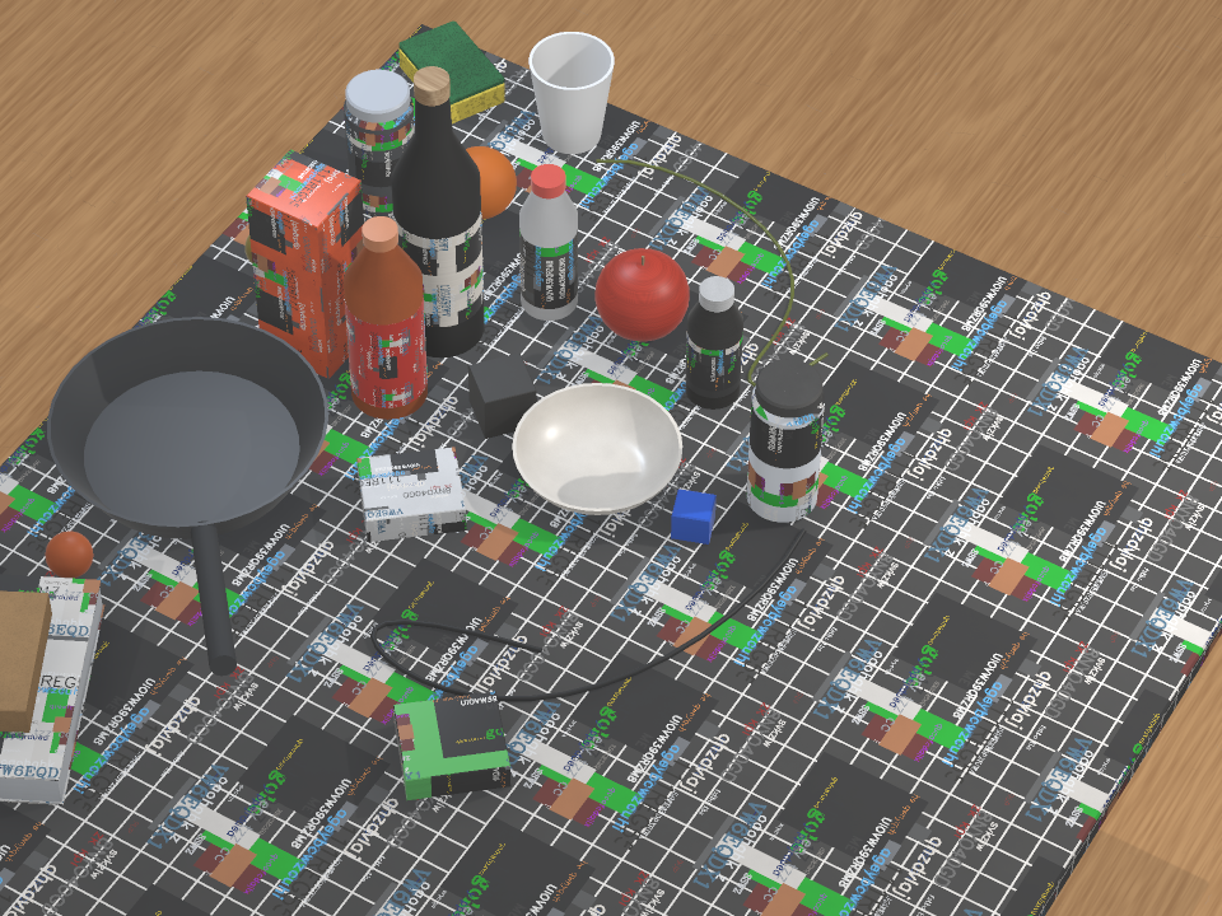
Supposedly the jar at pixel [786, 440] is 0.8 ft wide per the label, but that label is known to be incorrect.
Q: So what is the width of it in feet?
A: 0.2 ft
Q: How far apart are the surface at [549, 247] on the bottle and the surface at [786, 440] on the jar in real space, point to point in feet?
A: 1 ft
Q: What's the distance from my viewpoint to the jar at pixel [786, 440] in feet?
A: 9.6 ft
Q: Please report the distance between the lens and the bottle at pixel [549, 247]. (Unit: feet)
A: 10.2 ft
